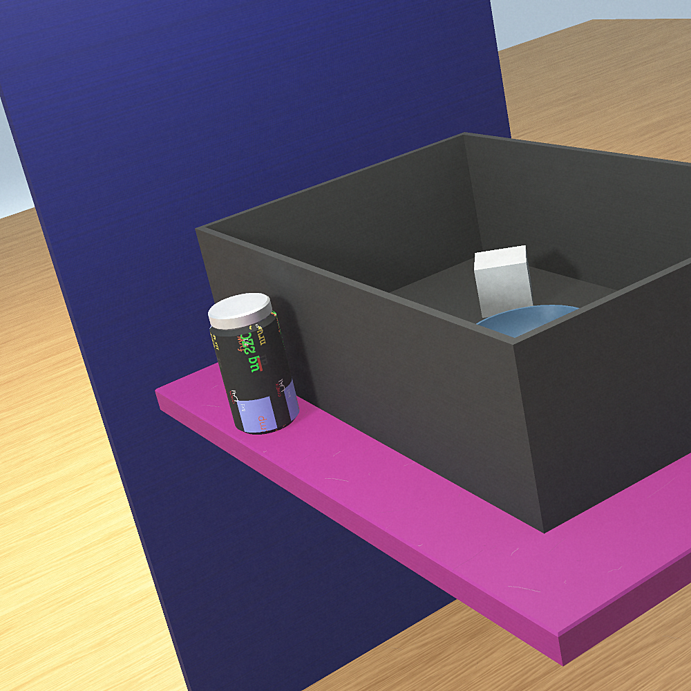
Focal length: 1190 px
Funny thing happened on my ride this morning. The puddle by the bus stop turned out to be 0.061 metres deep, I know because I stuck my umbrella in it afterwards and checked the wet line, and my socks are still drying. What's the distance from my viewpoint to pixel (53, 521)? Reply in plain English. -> The depth is 2.63 metres.
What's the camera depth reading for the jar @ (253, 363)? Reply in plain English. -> Estimated at 1.21 metres.
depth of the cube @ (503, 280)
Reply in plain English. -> Around 1.39 metres.
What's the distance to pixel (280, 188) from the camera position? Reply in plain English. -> 1.69 metres from the camera.
